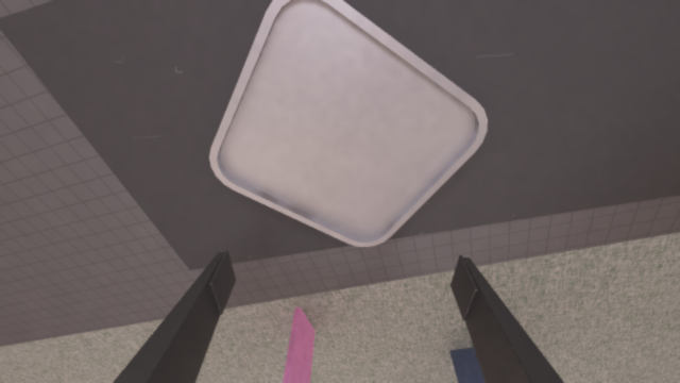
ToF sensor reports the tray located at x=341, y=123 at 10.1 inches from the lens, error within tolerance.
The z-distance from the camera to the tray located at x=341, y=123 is 10.1 inches.
